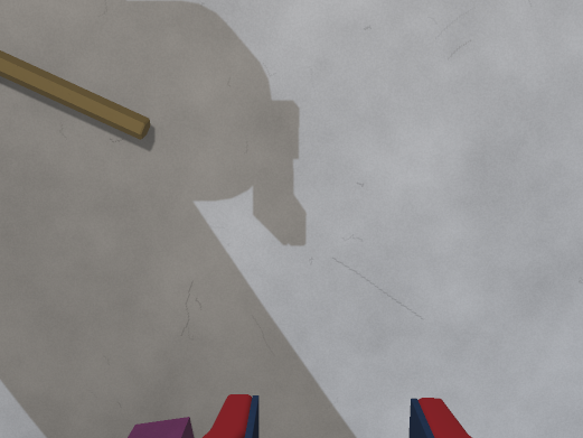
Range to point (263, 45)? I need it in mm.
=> 202 mm.
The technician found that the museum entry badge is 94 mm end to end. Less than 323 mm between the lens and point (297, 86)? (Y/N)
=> Y.
